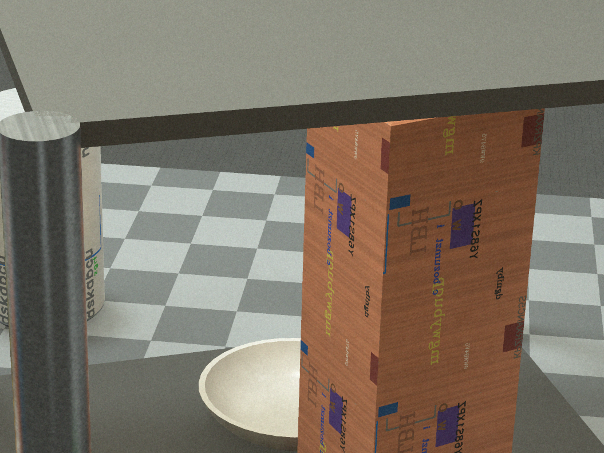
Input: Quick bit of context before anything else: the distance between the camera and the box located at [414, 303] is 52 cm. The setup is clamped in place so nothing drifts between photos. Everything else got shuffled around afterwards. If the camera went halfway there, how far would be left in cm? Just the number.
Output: 26
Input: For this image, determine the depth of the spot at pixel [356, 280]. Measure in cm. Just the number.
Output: 52.5
